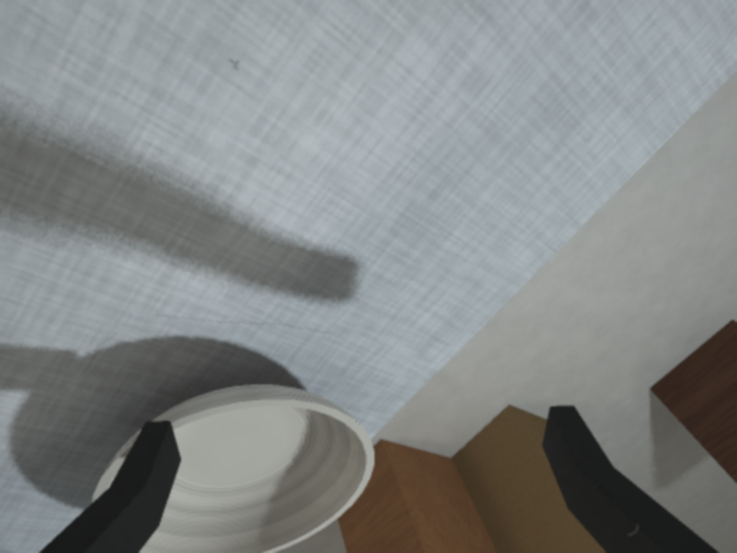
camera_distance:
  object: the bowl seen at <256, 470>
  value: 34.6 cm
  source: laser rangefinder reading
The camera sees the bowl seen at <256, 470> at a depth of 34.6 cm.
